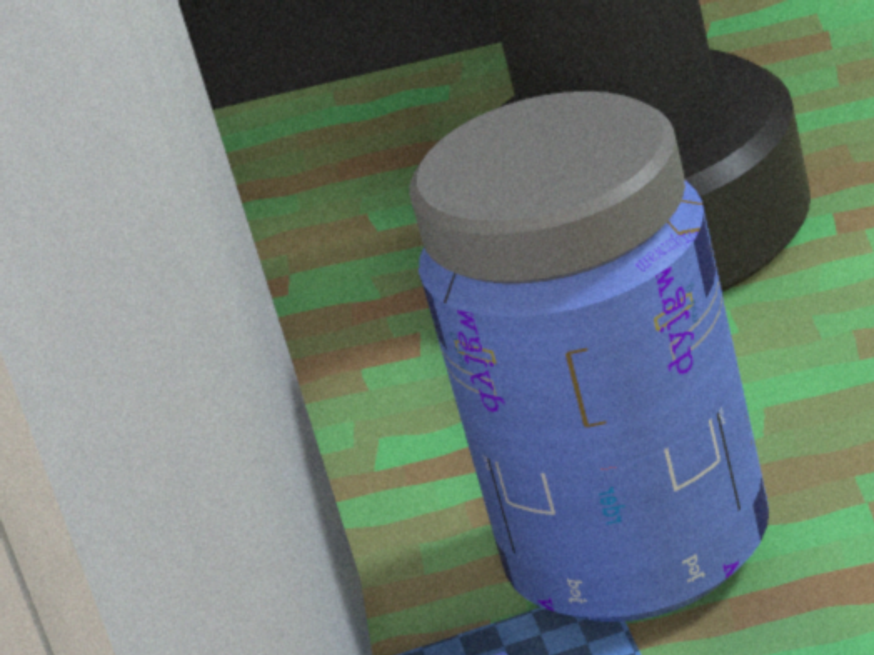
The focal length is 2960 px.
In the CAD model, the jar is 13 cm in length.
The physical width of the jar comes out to 7 cm.
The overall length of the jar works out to 13 cm.
